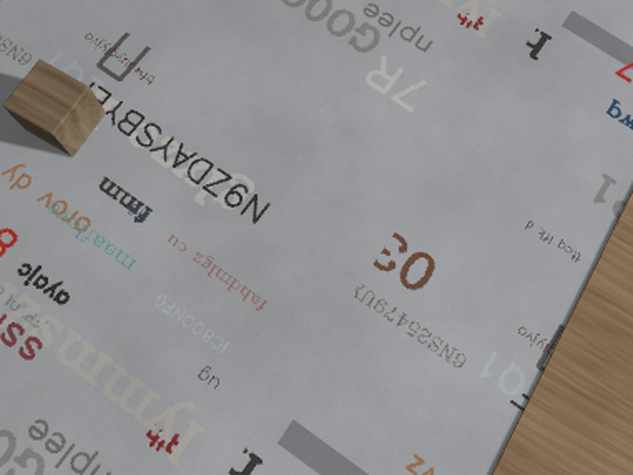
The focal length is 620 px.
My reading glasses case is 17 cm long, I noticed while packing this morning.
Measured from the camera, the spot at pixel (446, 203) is 24 cm away.
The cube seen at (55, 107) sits 22 cm from the camera.
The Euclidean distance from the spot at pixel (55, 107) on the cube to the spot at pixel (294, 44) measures 10 cm.
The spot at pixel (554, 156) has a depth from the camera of 25 cm.
